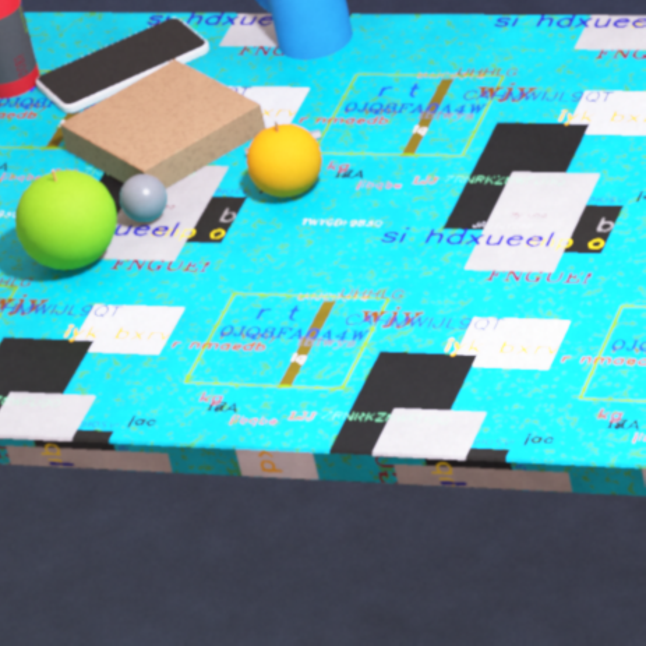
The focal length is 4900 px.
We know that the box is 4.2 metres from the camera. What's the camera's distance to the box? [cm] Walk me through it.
Depth ≈ 420.0 cm (given)
No estimate is needed, so the answer is 420.0 cm.
